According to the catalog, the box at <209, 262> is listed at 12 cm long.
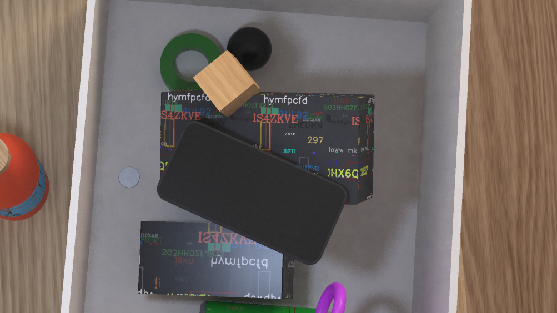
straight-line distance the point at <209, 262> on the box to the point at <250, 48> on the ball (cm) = 18
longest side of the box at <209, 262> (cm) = 12
